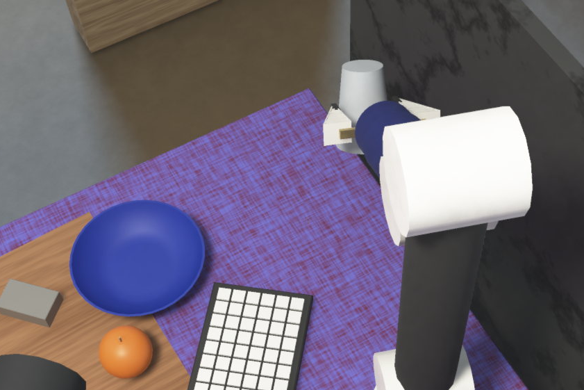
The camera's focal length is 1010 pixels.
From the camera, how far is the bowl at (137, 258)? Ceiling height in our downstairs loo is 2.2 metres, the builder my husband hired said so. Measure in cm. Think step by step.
Actual span ≈ 17.4 cm
Edge pixels: (72, 279), (202, 236)
Span in pixels = √((202 − 72)² + (279 − 236)²) = 137 px
Distance = focal length × actual span / span in pixels = 1010 × 17.4 / 137 = 128.3 cm
